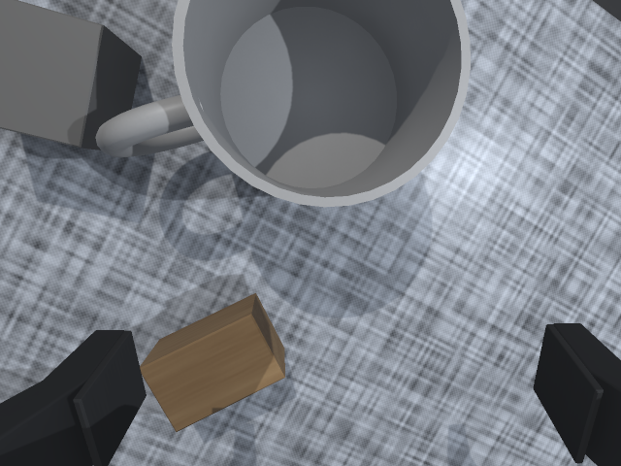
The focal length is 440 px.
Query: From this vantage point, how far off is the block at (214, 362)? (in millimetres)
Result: 188 millimeters
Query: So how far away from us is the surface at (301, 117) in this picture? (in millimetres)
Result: 206 millimeters
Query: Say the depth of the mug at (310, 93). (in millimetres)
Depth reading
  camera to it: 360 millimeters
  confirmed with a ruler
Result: 360 millimeters
